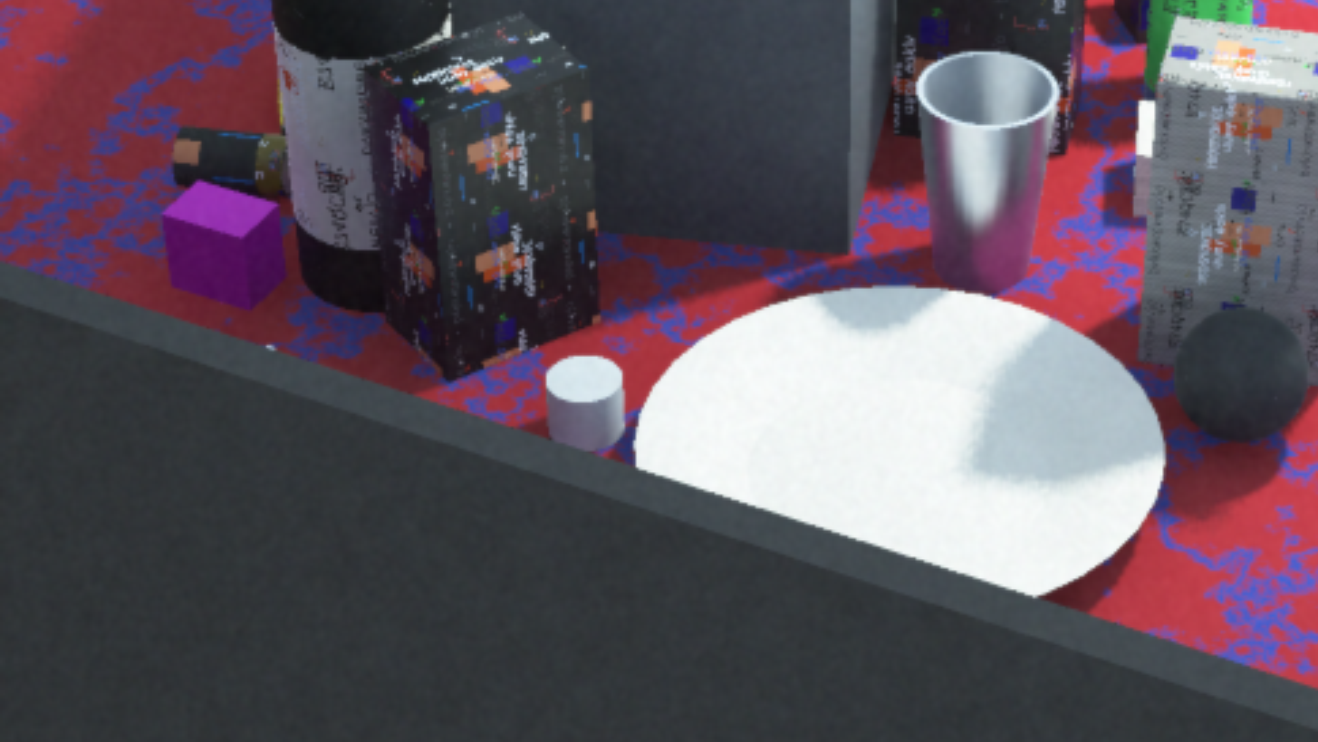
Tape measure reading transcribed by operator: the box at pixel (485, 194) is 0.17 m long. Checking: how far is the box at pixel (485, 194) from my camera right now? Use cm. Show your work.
Actual size = 17.0 cm (given)
Edge pixels: (472, 30), (502, 360)
Size in pixels = √((502 − 472)² + (360 − 30)²) = 331 px
Focal length ≈ 3500 px
Depth = focal length × actual size ÷ size in pixels = 3500 × 17.0 ÷ 331 = 179.8 cm
